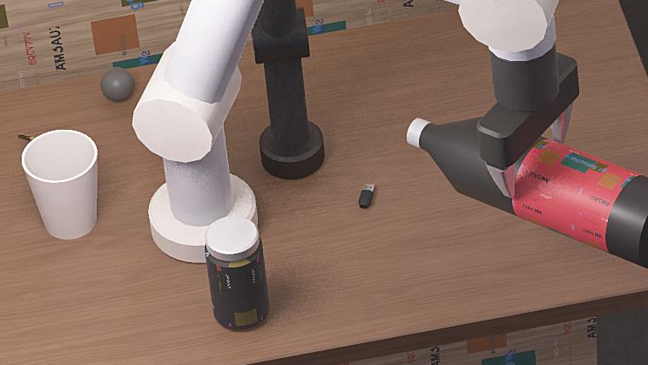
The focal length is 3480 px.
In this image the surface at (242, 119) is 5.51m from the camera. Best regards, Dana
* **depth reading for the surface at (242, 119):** 5.51m
